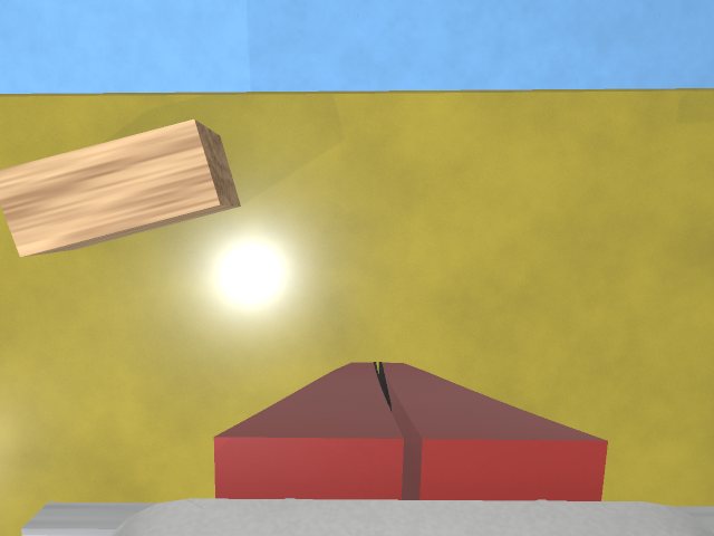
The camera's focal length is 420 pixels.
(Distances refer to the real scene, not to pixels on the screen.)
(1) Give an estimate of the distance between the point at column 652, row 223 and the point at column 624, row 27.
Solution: Roughly 32in
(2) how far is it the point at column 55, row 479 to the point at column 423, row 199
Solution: Roughly 11in
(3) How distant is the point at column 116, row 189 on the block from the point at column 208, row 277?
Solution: Roughly 2.7in
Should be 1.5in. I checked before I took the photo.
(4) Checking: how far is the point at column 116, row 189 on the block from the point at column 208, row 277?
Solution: 1.5in
